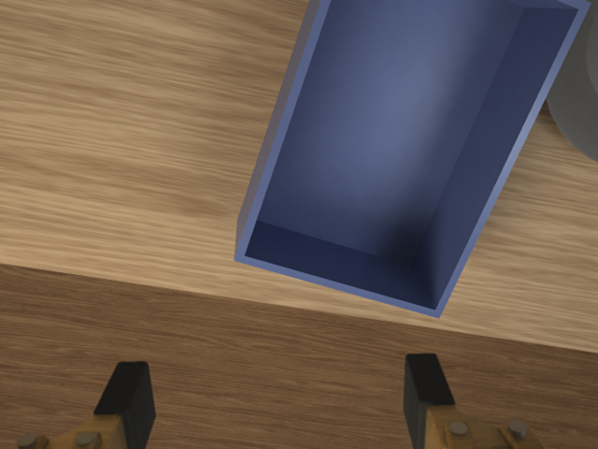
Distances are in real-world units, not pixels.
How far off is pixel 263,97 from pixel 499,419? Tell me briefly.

Looks like 1478 millimeters.

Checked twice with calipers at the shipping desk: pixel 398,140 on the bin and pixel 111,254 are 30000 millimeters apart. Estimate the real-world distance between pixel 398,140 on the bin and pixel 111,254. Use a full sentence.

I think there's been a mix-up: it looks like 257 millimeters, not 30000 millimeters.

